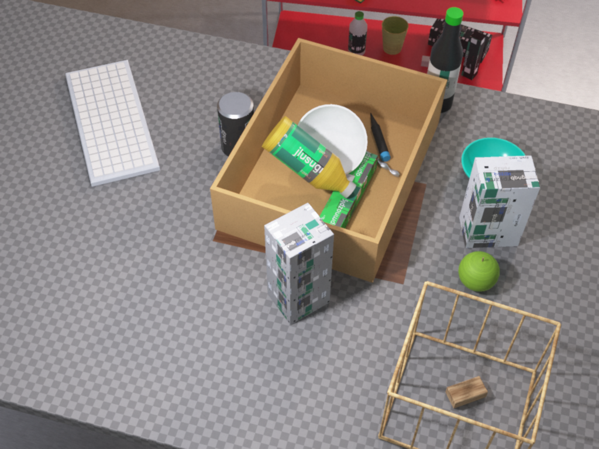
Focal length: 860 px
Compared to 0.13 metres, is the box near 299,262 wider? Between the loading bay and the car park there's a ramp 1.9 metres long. no
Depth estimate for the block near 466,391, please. around 1.35 metres
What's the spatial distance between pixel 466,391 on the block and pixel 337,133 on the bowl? around 0.53 metres
